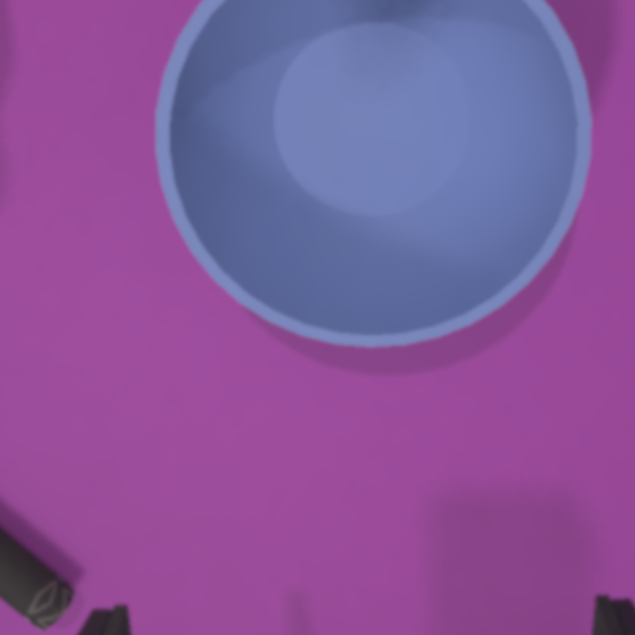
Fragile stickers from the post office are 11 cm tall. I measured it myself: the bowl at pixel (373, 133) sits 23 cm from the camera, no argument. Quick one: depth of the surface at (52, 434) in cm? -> around 28.1 cm
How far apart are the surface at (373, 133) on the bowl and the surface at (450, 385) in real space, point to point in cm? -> around 8.5 cm
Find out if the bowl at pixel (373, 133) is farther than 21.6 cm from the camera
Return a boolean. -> true
